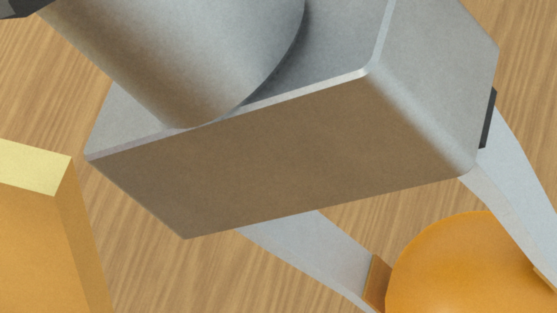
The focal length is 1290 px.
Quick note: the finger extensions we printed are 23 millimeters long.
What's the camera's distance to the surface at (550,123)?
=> 1758 millimeters
